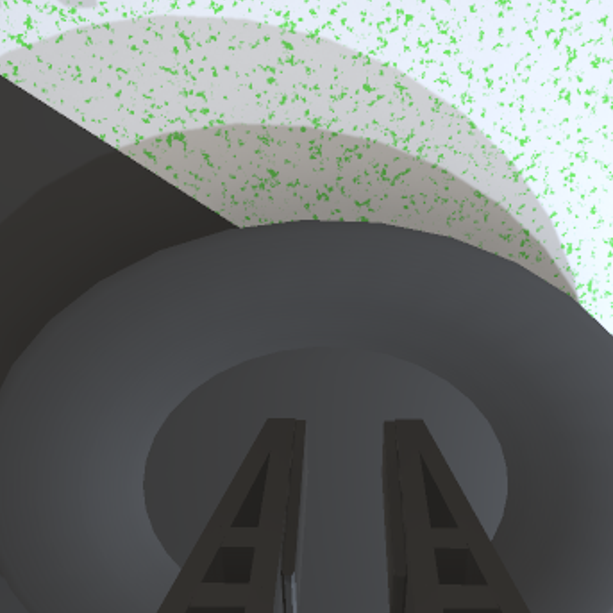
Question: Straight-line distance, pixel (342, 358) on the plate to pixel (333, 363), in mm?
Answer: 3

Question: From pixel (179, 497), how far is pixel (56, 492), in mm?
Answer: 35

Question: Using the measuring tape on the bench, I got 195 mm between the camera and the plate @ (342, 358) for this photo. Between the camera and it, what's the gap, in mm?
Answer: 195

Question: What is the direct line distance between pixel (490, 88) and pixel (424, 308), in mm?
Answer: 55

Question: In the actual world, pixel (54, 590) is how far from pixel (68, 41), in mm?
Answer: 161

